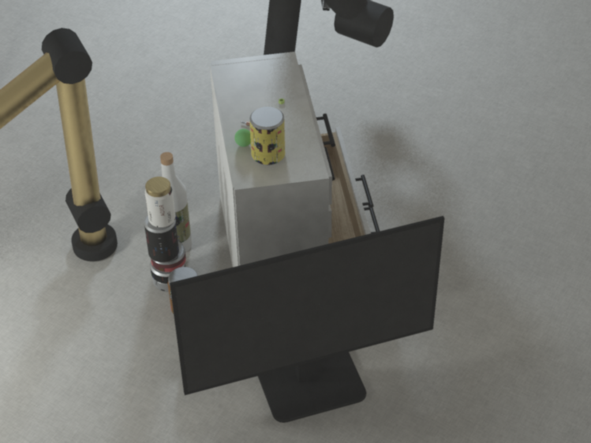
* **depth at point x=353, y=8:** 10 ft
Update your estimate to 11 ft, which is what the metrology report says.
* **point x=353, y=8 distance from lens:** 11 ft
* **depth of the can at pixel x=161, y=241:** 10 ft
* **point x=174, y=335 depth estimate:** 11 ft
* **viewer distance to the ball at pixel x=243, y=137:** 10 ft
